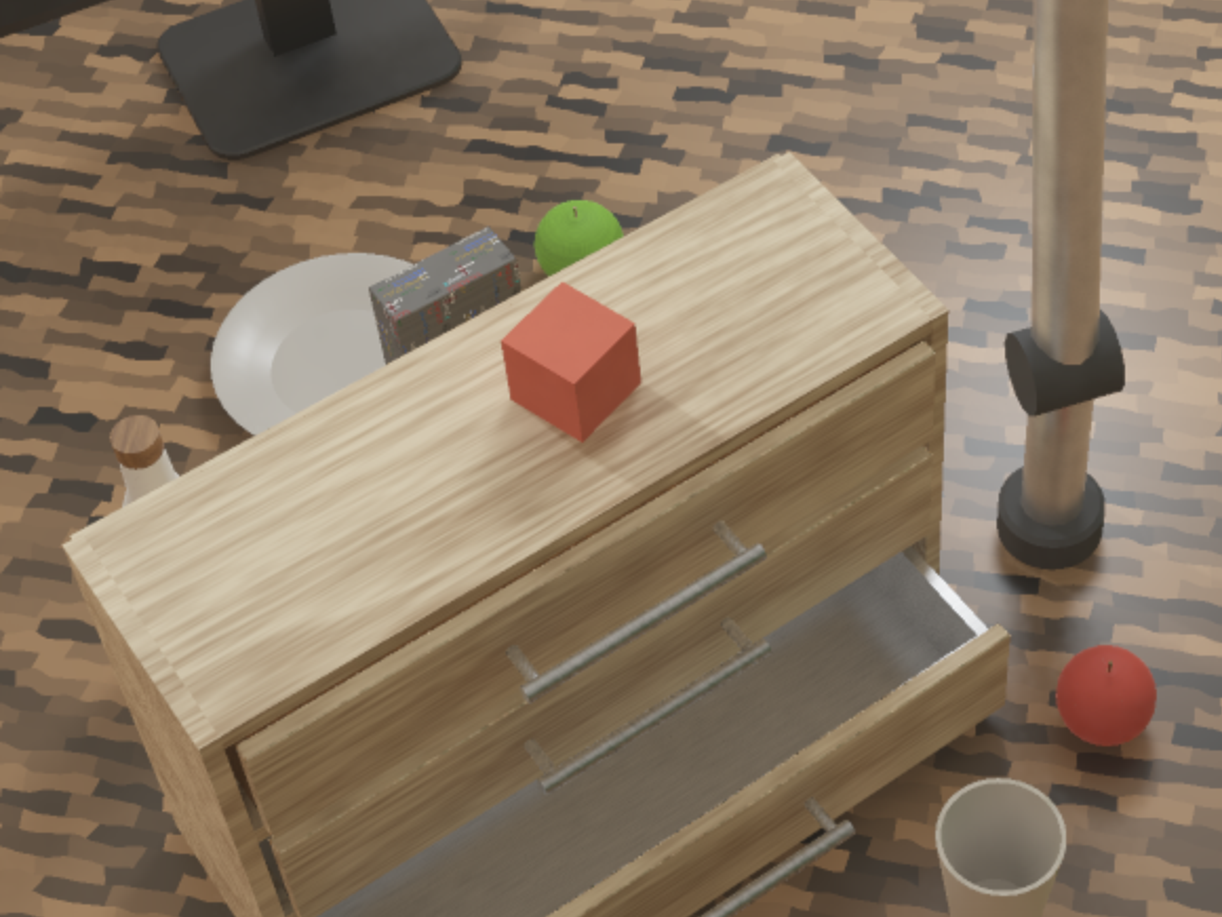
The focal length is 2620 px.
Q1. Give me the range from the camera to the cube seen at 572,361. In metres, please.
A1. 1.49 m

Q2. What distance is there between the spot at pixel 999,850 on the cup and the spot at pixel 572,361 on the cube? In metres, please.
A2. 0.44 m

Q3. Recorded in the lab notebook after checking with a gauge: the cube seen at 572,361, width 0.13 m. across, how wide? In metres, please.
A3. 0.13 m

